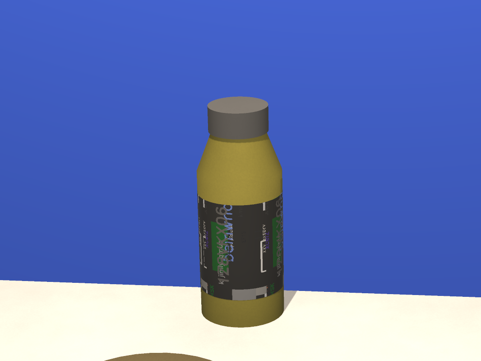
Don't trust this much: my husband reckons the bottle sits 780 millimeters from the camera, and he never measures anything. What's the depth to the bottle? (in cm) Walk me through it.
Actual size ≈ 11.6 cm
Edges: (237, 96), (243, 327)
Apparent size = √((243 - 237)² + (327 - 96)²) = 231 px
Focal length ≈ 1340 px
Distance from the camera = focal length × actual size / apparent size = 1340 × 11.6 / 231 = 67.3 cm
